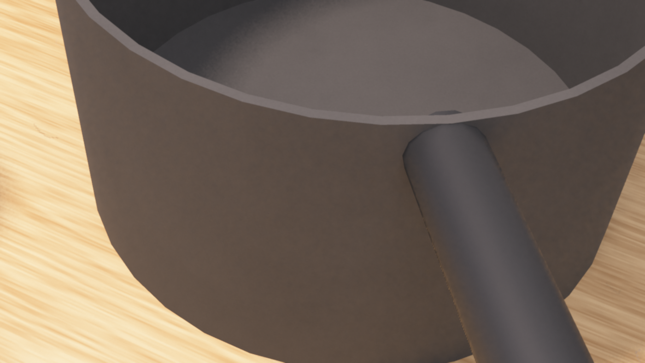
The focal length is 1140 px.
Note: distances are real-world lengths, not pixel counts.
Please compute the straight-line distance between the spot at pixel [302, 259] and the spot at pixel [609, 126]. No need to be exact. Approximately 4 inches.
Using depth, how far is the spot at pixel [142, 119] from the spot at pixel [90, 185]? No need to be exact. Approximately 4 inches.
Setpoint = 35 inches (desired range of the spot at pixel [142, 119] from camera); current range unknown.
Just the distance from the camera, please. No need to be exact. Approximately 12 inches.
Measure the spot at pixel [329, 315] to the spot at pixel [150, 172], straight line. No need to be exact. Approximately 3 inches.
